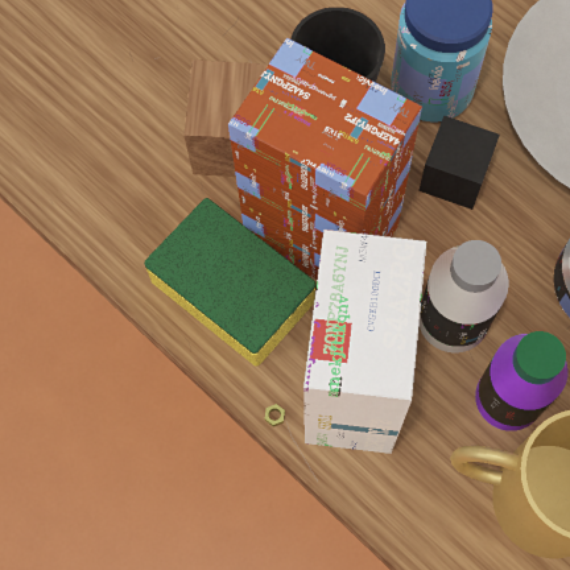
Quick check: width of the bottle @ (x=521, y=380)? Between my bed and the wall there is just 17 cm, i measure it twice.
~4.5 cm

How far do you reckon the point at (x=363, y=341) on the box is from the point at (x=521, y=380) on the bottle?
~11.7 cm

